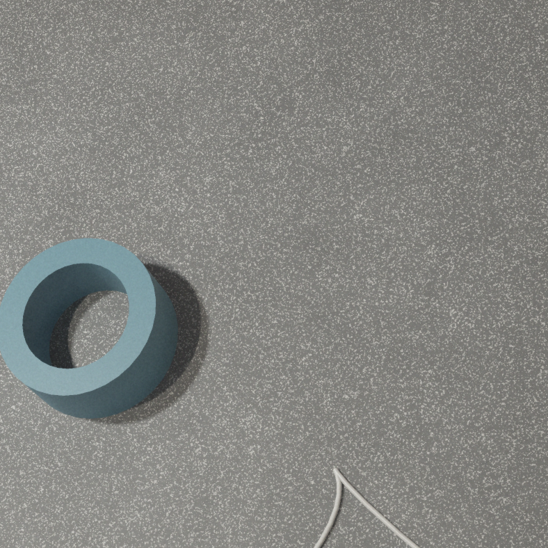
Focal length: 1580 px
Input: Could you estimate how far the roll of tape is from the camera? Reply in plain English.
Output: The roll of tape has a depth from the camera of 109.5cm.
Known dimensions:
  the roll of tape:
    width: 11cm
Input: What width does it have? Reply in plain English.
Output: The true width of the roll of tape is 11cm.
